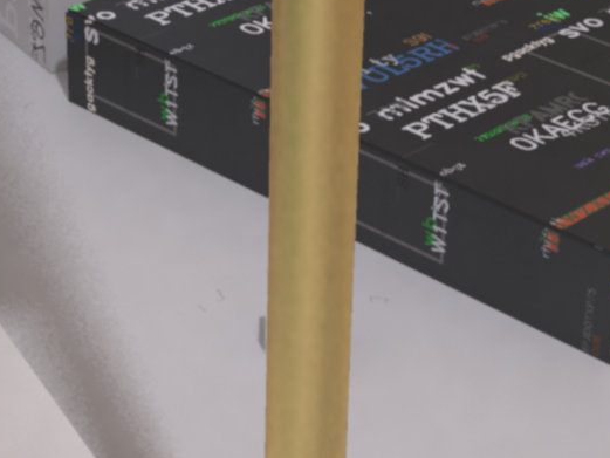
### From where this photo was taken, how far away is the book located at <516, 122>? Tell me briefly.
Estimated at 576 millimeters.

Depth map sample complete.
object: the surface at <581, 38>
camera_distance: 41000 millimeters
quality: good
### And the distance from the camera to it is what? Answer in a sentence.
I think there's been a mix-up: it looks like 626 millimeters, not 41000 millimeters.

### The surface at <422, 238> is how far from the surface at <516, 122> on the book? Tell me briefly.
Straight line: 44 millimeters.

